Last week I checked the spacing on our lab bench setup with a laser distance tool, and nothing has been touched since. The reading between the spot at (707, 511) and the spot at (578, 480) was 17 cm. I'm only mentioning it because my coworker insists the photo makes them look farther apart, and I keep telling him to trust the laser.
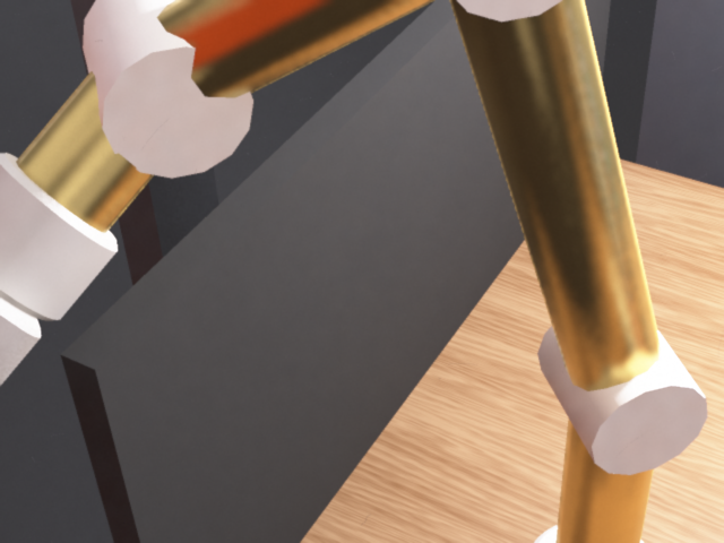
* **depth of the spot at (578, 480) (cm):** 58
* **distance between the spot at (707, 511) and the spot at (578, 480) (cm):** 17
